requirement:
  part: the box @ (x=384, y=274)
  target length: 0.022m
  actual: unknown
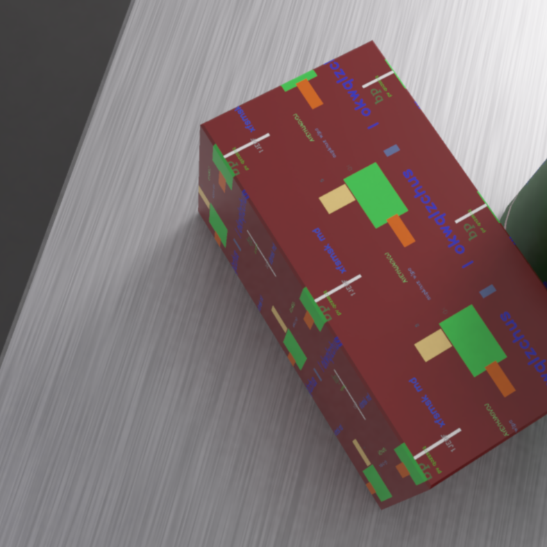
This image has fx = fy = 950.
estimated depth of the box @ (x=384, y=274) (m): 0.269
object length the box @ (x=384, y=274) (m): 0.122
